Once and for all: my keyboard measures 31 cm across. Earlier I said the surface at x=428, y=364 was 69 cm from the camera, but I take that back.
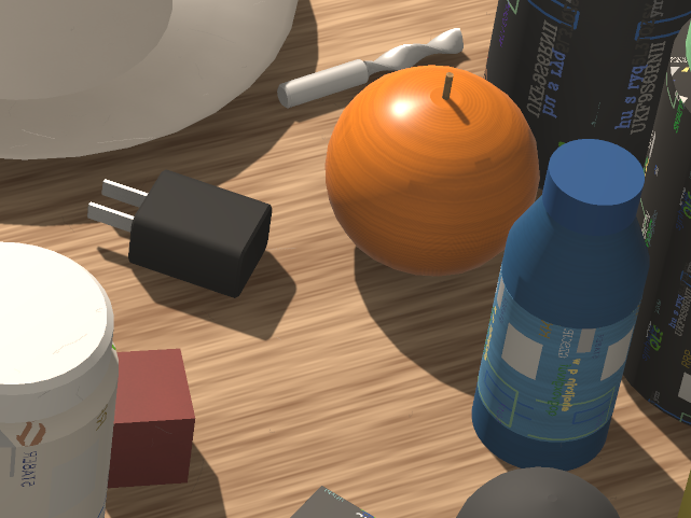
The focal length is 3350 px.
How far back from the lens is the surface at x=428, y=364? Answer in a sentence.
I'd estimate 112.4 cm.
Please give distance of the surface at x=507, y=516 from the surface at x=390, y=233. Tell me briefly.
Approximately 14.3 cm.
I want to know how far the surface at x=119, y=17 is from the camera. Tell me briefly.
Roughly 122.6 cm from the viewpoint.
